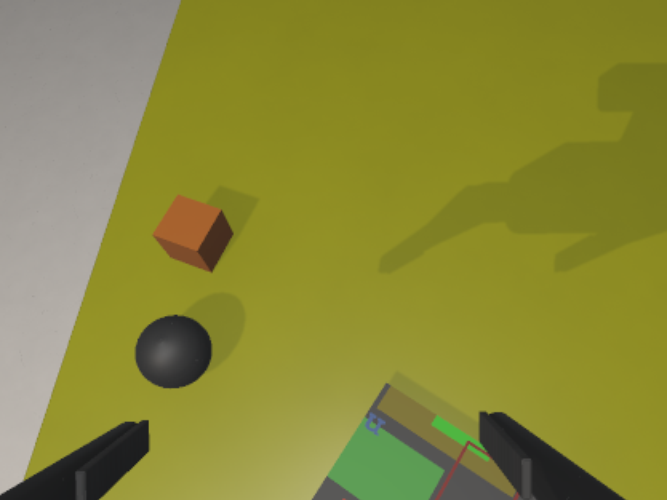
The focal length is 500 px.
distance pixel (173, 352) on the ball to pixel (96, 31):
167.2 centimeters.
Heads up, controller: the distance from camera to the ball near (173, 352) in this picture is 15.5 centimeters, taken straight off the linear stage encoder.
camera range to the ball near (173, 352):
15.5 centimeters.
